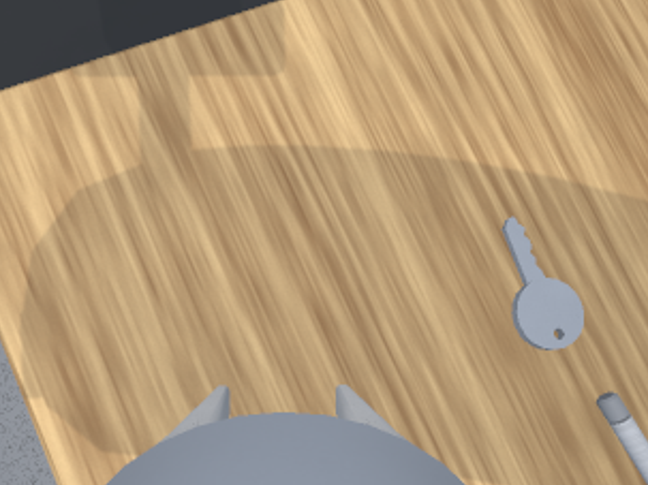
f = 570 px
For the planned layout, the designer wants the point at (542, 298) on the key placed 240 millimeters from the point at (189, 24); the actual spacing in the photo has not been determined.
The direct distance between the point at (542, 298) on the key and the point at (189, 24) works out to 323 millimeters.
